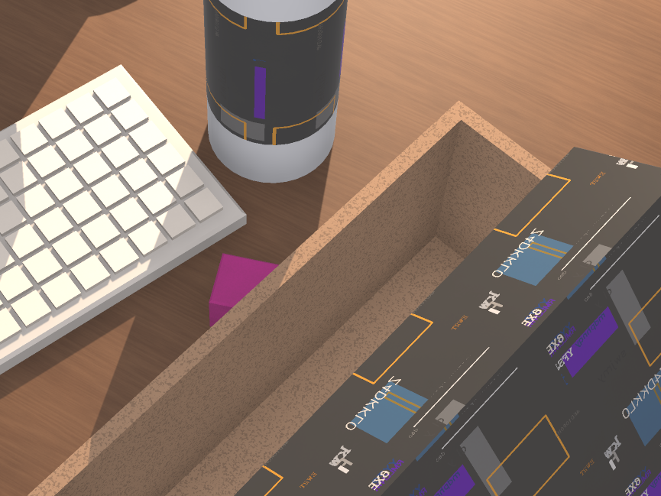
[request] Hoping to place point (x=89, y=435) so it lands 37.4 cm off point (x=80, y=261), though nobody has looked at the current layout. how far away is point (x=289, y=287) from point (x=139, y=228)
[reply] 15.1 cm
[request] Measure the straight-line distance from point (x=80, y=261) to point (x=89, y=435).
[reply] 9.9 cm
